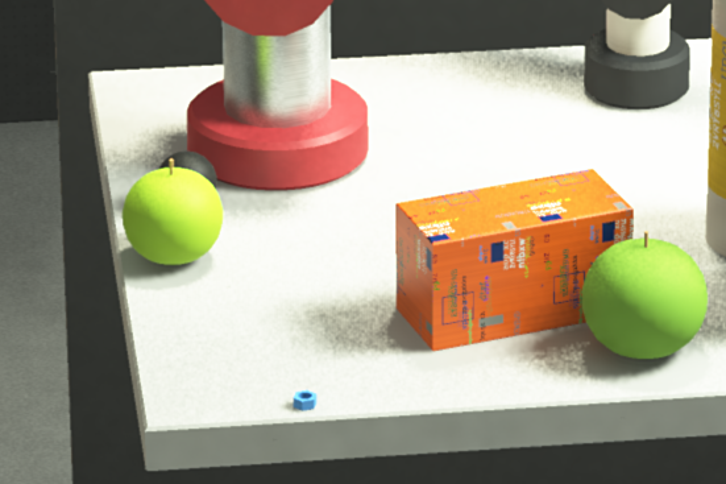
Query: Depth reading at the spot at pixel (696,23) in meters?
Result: 3.48 metres
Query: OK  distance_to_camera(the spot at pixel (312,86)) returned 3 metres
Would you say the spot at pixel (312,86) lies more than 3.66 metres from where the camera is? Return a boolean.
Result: false
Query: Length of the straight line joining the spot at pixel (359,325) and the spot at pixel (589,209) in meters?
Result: 0.16 metres
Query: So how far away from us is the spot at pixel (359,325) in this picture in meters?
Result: 2.83 metres
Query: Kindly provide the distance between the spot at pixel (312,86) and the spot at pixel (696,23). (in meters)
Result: 0.59 metres
